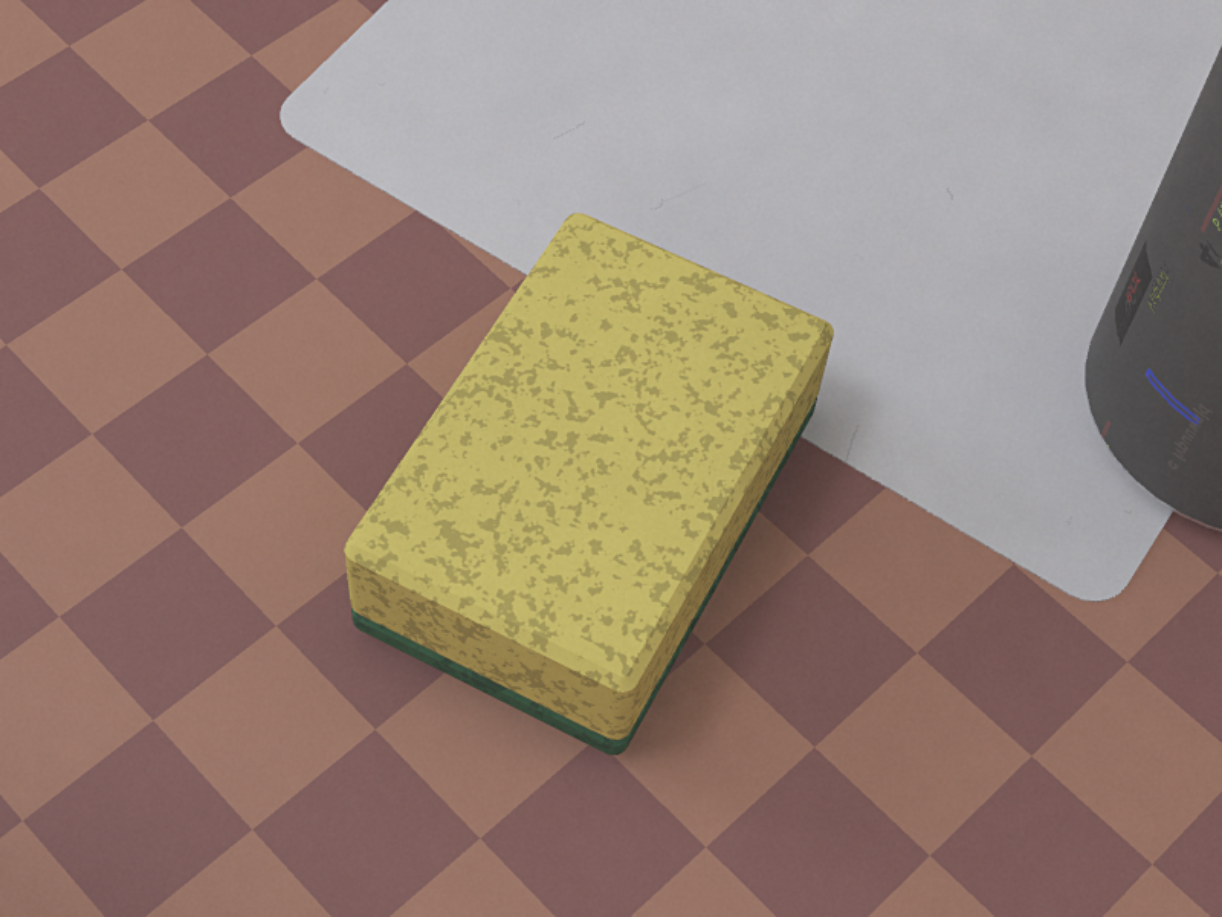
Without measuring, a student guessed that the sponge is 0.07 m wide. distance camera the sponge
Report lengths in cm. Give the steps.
True size ≈ 6.1 cm
Edge pixels: (446, 394), (733, 554)
Size in the image = √((733 - 446)² + (554 - 394)²) = 329 px
Focal length ≈ 2060 px
Distance = focal length · true size / size in the image = 2060 · 6.1 / 329 = 38.2 cm
